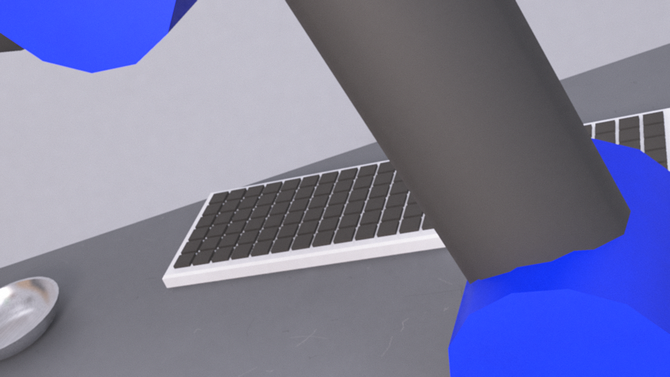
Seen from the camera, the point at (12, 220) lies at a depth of 119 in.
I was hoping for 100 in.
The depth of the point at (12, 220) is 119 in.
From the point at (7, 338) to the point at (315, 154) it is 72 in.
